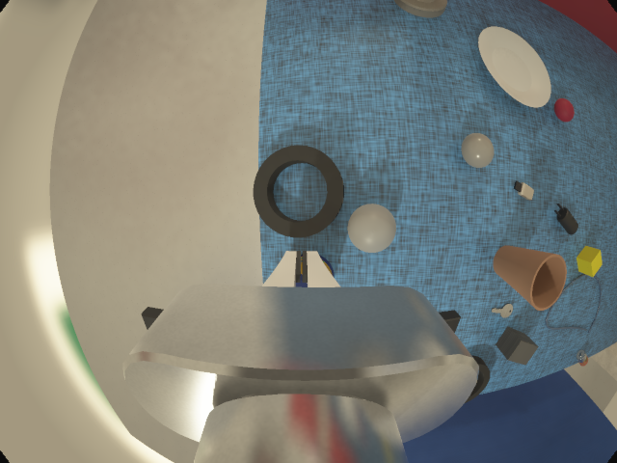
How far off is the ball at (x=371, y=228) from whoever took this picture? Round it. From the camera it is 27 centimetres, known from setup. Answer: 27 centimetres
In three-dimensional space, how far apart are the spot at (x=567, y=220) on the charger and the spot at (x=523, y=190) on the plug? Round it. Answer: 12 centimetres
